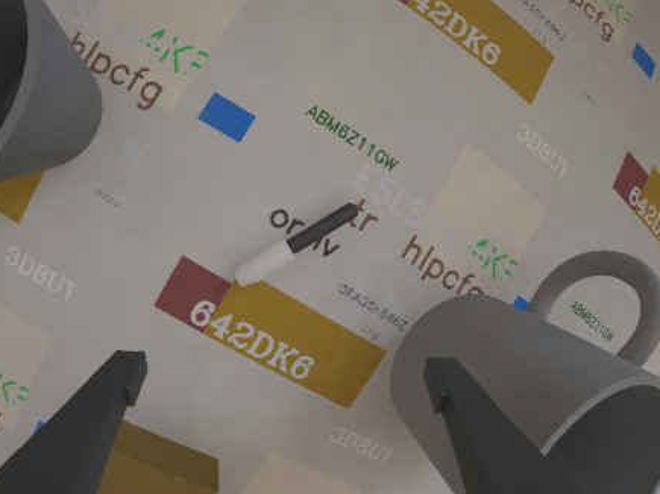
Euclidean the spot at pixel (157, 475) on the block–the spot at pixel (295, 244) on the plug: 10.6 cm.
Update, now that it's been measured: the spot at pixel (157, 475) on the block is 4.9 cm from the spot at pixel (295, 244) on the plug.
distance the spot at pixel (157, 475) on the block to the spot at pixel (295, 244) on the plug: 4.9 cm.
